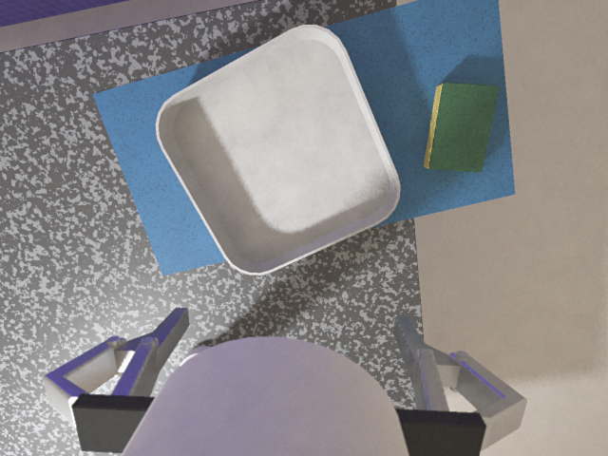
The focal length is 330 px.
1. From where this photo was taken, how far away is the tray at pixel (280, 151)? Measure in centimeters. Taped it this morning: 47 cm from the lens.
47 cm
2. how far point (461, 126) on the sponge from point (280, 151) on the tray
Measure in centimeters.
24.5 cm
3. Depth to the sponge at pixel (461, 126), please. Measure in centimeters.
43.1 cm
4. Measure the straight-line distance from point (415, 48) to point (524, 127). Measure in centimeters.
81.8 cm
